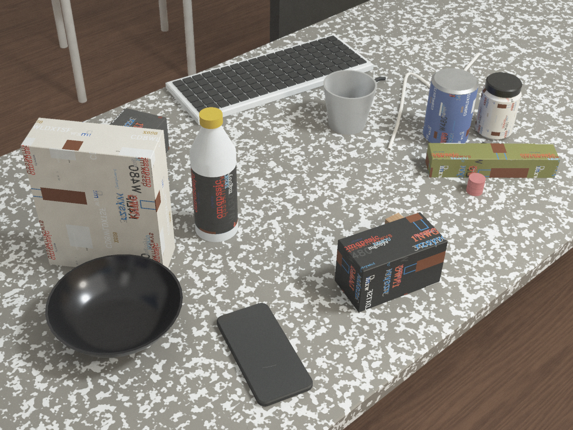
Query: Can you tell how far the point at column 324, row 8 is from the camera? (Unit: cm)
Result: ~243.5 centimeters
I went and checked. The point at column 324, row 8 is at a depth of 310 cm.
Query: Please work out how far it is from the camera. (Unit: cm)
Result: 310 centimeters
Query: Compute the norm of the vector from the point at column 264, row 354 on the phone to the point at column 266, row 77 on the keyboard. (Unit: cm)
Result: ~78.4 centimeters
